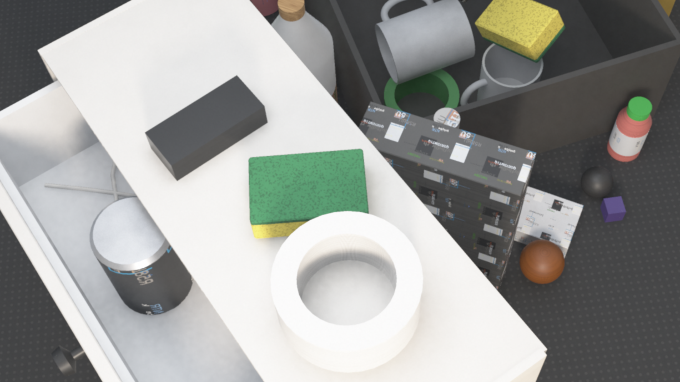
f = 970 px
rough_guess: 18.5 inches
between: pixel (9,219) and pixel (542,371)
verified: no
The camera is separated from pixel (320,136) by 33.5 inches.
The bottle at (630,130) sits 50.3 inches from the camera.
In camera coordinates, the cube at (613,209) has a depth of 50.4 inches.
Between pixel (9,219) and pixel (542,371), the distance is 26.7 inches.
